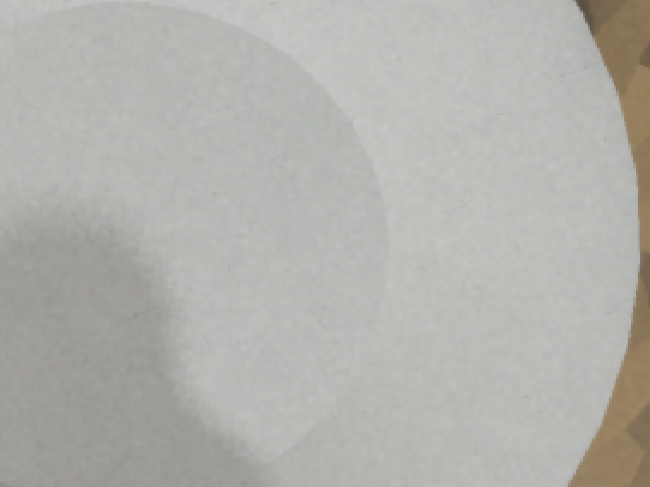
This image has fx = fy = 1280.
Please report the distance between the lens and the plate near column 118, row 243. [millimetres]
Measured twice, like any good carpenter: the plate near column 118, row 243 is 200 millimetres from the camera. 200 millimetres
